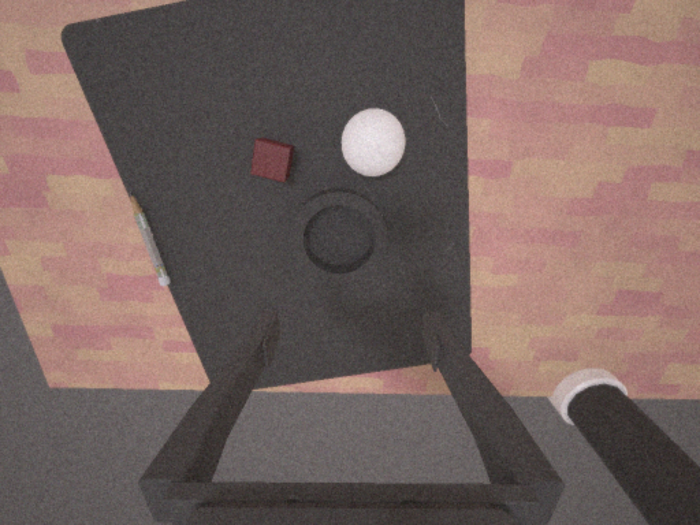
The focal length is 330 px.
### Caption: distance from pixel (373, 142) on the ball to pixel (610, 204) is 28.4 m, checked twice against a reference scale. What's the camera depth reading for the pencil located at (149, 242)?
approximately 35.3 cm

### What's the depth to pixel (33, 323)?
approximately 40.4 cm

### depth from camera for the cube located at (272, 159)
approximately 30.1 cm

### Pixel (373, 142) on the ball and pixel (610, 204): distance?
I think there's been a mix-up: it looks like 28.4 cm, not 28.4 m.

